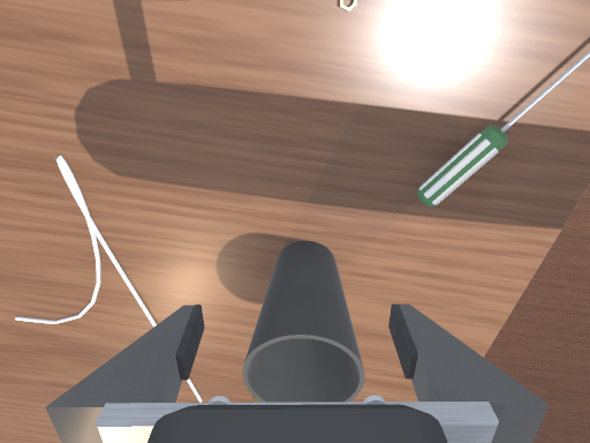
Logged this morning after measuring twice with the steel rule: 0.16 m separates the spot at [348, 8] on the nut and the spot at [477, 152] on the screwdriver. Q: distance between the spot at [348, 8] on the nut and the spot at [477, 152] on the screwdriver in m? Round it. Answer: 0.16
